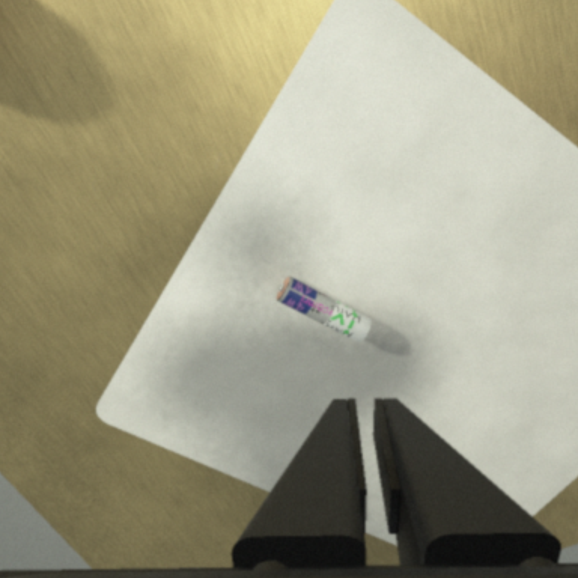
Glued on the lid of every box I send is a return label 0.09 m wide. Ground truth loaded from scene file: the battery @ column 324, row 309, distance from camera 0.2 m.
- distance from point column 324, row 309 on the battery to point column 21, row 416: 0.17 m
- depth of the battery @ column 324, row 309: 0.2 m
